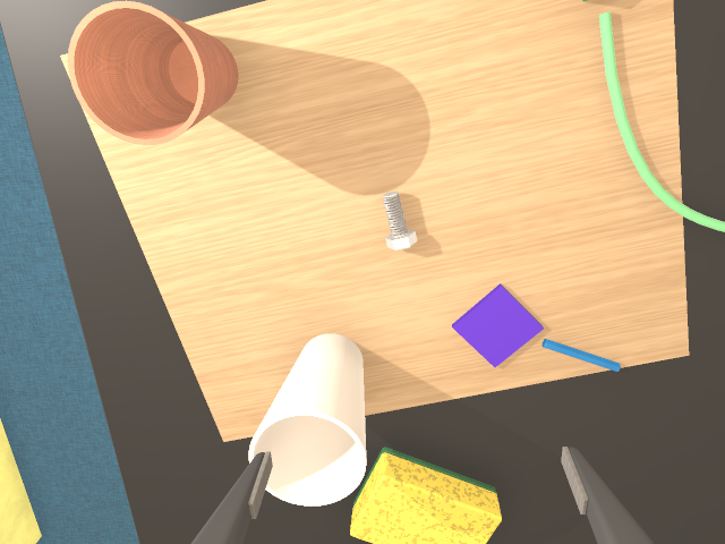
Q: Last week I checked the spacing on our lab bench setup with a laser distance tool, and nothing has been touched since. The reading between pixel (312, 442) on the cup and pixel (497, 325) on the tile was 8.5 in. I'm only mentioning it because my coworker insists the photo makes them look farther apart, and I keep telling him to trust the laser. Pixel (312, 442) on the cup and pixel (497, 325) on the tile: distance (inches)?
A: 8.5 in
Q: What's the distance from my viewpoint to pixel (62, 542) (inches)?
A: 78.7 in
